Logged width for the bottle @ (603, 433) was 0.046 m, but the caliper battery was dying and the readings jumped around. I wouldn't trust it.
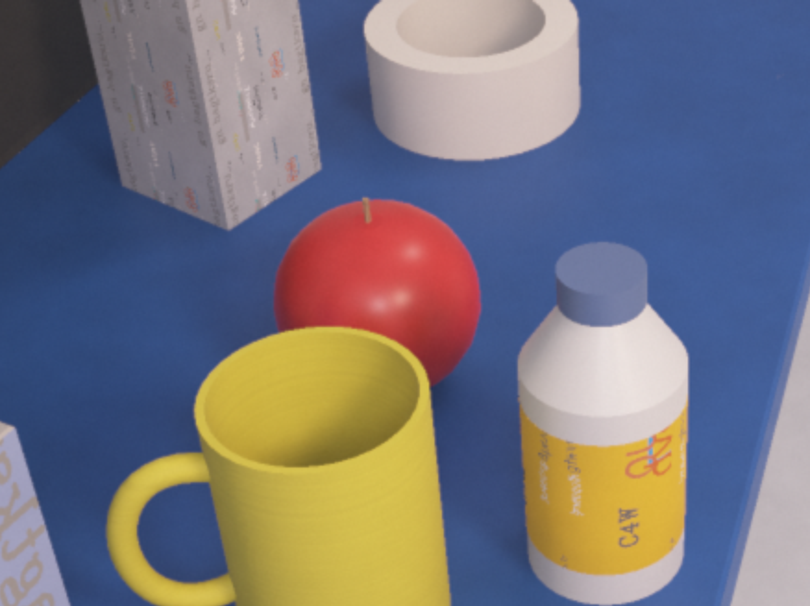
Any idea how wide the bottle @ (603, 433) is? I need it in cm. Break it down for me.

Distance: about 58.4 cm
Edge pixels: (520, 423), (687, 423)
Span in pixels = 687 - 520 = 167 px
Focal length: about 1710 px
Actual span = distance * span in pixels / focal length = 58.4 * 167 / 1710 = 5.7 cm
